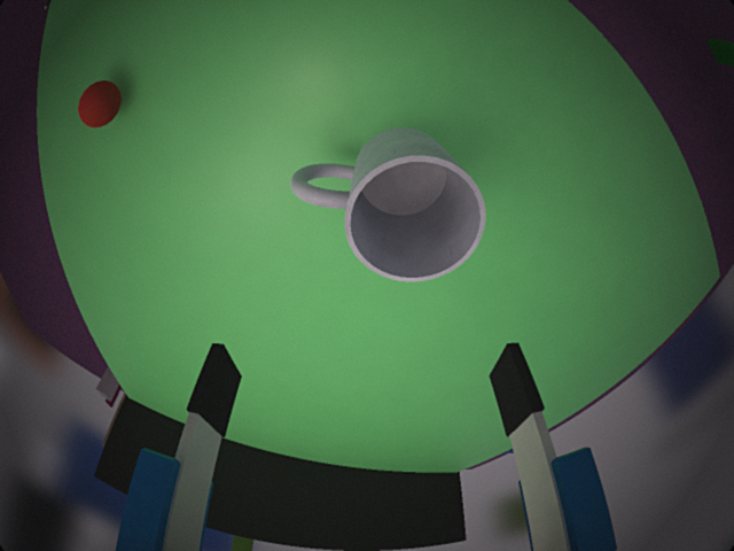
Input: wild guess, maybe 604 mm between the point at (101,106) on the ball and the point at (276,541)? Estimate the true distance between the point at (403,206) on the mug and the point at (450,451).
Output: Roughly 708 mm in a straight line.
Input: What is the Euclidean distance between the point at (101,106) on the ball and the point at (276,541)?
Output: approx 913 mm
